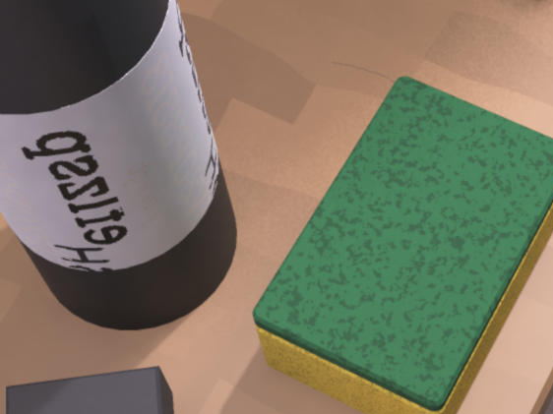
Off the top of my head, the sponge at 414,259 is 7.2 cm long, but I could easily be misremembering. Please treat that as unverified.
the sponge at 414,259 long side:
9.2 cm
